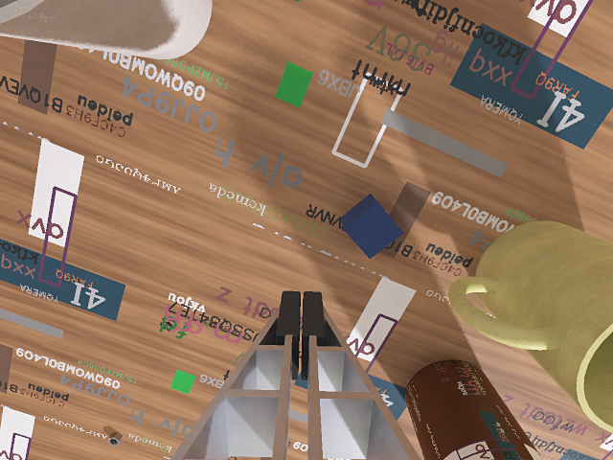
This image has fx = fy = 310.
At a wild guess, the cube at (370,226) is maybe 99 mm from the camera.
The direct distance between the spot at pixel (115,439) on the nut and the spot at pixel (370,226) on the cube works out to 289 mm.
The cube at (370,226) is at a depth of 186 mm.
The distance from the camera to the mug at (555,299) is 154 mm.
